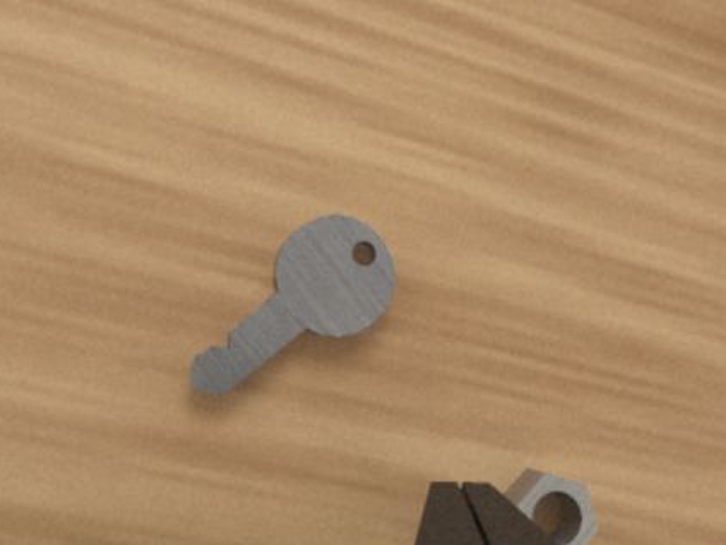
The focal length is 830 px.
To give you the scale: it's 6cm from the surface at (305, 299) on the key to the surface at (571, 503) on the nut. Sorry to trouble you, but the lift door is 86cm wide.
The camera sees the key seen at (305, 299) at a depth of 14cm.
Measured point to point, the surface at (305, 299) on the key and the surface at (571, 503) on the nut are 6cm apart.
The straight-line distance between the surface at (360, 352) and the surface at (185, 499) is 4cm.
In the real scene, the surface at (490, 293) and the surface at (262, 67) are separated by 6cm, point to point.
